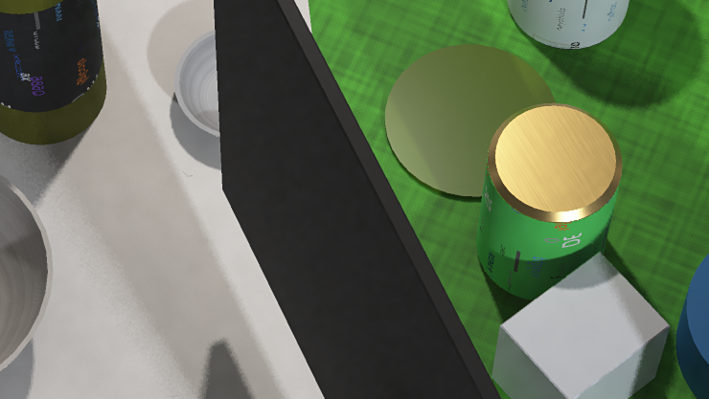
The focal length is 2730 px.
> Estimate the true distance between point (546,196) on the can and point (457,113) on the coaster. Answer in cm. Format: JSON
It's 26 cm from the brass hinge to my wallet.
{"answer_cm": 15.8}
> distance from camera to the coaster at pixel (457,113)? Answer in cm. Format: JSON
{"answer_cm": 162.6}
